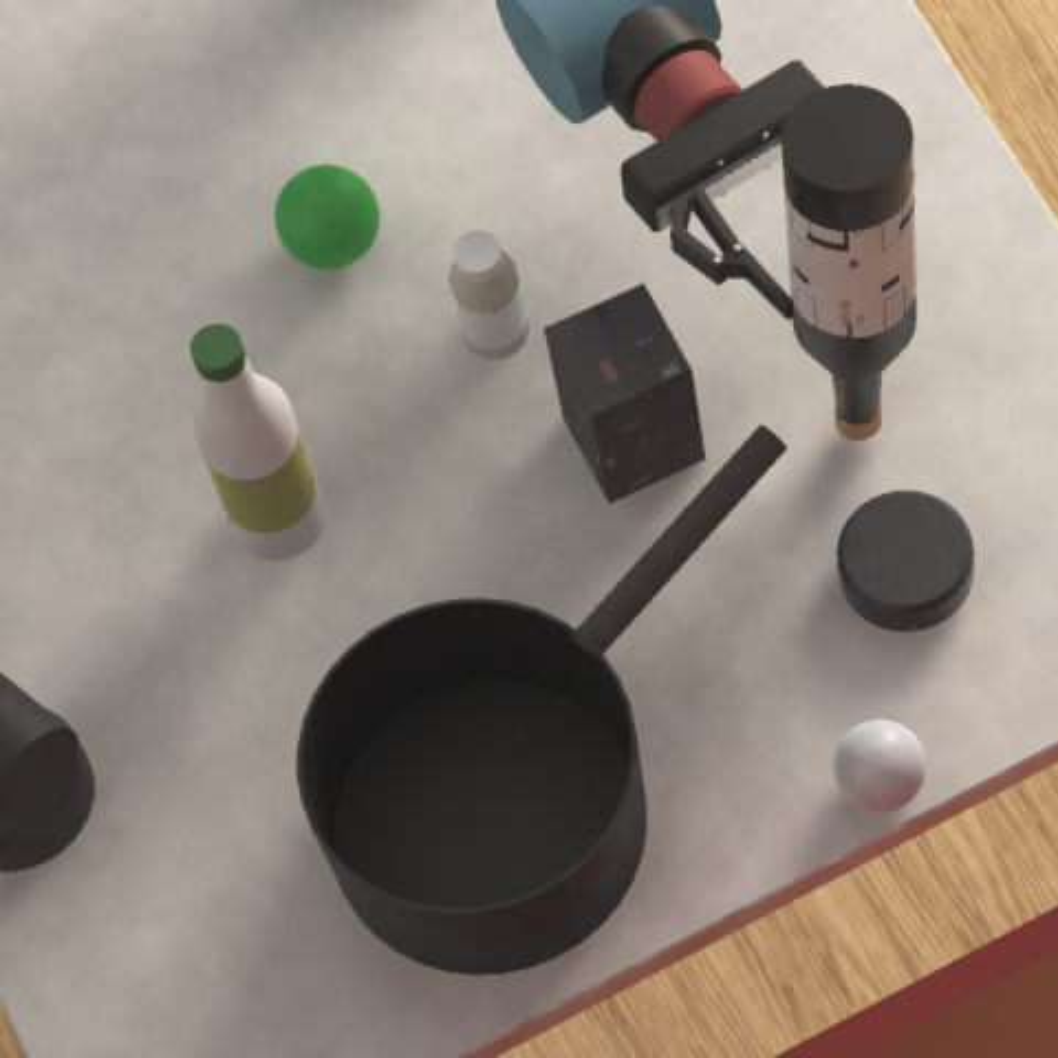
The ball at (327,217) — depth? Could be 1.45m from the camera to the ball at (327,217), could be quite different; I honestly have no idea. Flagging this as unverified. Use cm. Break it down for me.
True size ≈ 6.4 cm
Opposite edges: (290, 180), (362, 252)
Size in pixels = sqrt((362 - 290)^2 + (252 - 180)^2) = 102 px
Focal length ≈ 4230 px
Depth = focal length * true size / size in pixels = 4230 * 6.4 / 102 = 265.4 cm
